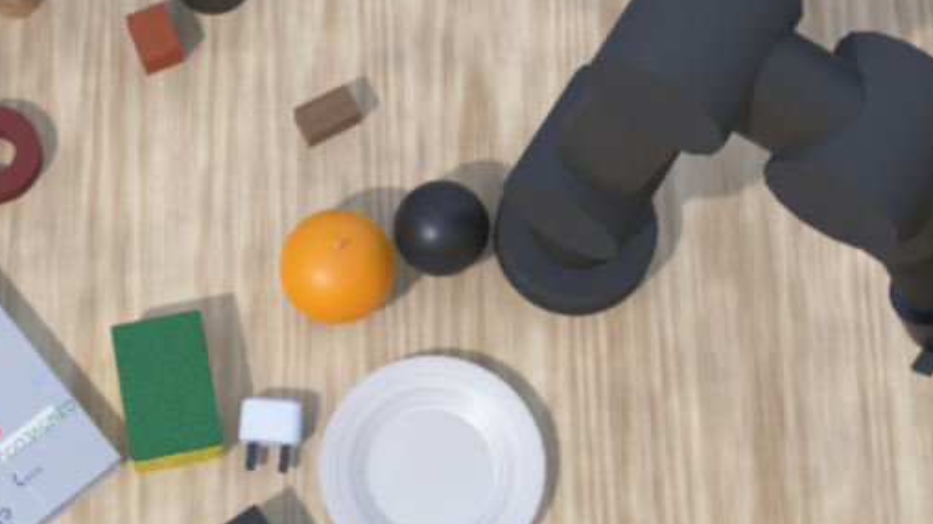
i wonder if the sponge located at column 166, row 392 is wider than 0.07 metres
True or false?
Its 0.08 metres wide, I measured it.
true
